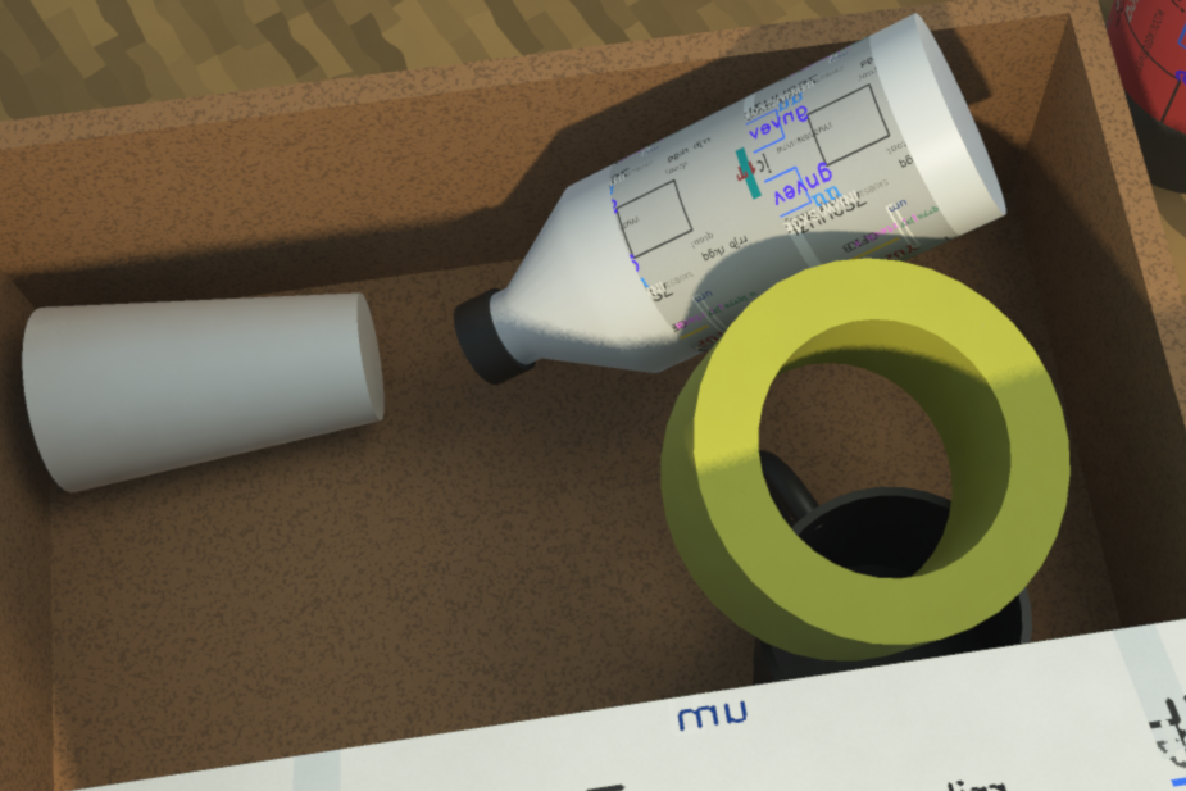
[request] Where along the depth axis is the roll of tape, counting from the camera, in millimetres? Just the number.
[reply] 504
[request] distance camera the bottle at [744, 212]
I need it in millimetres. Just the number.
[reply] 497
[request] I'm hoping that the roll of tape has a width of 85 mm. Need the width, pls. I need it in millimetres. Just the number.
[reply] 121
